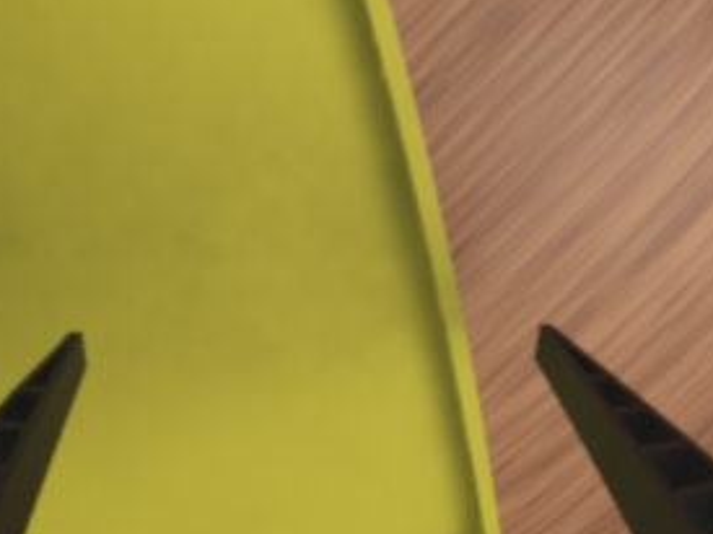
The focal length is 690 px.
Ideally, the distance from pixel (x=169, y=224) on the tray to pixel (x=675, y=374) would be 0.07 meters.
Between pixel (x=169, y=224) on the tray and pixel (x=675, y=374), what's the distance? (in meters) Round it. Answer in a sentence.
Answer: The 3D distance between pixel (x=169, y=224) on the tray and pixel (x=675, y=374) comes to 0.16 meters.
